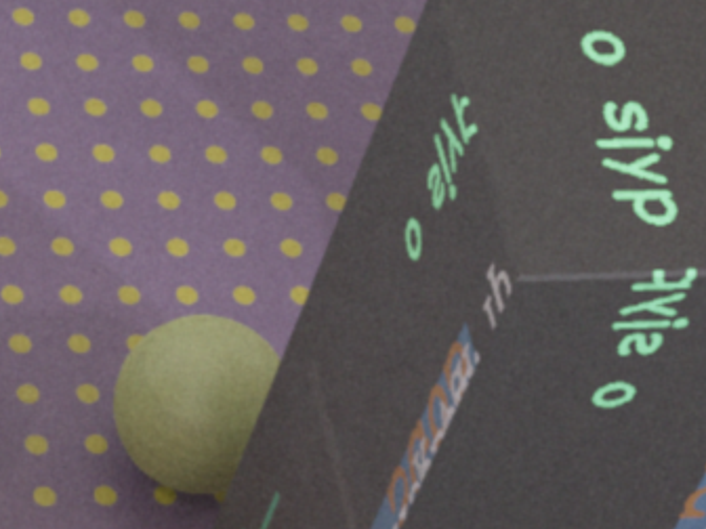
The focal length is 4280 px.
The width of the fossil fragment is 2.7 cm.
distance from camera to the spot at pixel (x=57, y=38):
103.5 cm
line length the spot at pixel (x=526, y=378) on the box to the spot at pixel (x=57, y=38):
28.6 cm
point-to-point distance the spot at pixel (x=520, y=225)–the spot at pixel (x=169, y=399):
19.4 cm
